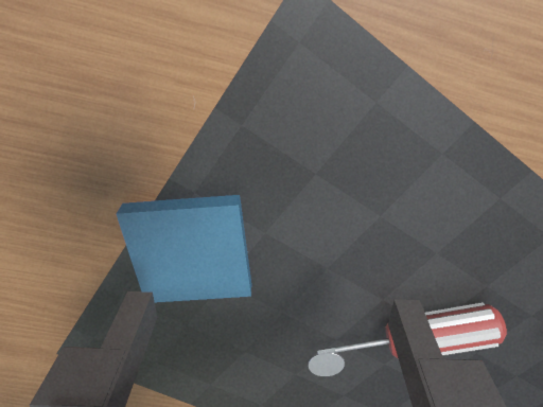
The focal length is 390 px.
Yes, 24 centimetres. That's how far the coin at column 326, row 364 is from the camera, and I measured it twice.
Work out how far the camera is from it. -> It's 24 centimetres away.
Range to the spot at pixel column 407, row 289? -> The depth is 21.2 centimetres.
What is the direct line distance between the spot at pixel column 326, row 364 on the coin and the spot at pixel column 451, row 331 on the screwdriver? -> 7.8 centimetres
